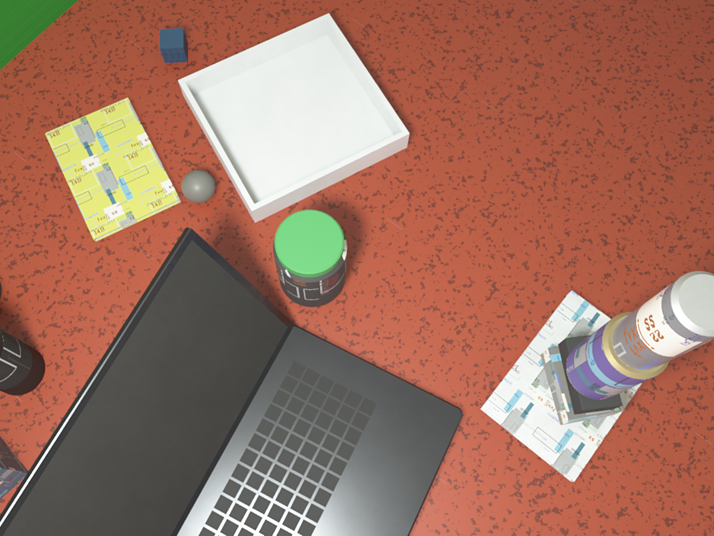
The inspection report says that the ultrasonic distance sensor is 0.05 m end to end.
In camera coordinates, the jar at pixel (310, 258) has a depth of 0.782 m.
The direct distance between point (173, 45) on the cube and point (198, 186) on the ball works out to 0.226 m.
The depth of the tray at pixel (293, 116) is 0.979 m.
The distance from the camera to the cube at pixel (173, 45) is 0.978 m.
